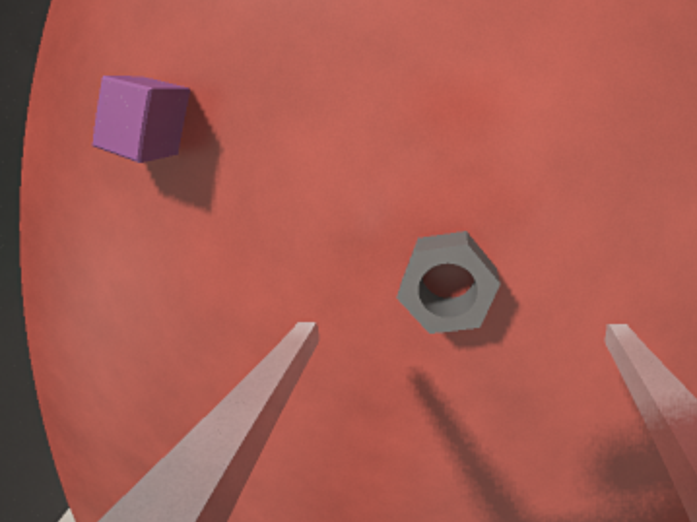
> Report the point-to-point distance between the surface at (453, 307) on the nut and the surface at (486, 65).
9cm
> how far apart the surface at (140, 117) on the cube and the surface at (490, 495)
23.6cm
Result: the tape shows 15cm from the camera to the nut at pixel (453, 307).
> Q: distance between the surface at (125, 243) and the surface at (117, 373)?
7.9cm
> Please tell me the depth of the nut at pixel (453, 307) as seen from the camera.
15cm
